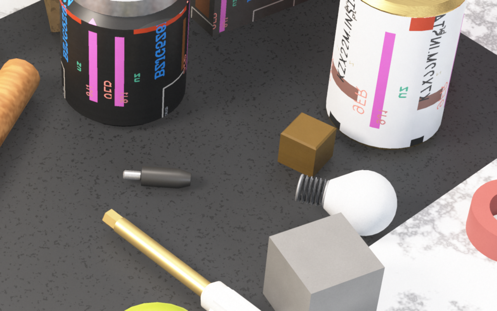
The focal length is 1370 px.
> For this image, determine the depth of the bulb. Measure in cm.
approximately 77.1 centimeters
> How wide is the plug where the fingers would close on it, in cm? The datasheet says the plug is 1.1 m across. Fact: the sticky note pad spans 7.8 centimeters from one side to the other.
I think there's been a mix-up: it looks like 1.1 centimeters, not 1.1 m.
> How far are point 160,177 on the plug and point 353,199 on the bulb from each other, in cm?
approximately 11.7 centimeters
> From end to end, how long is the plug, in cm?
approximately 4 centimeters
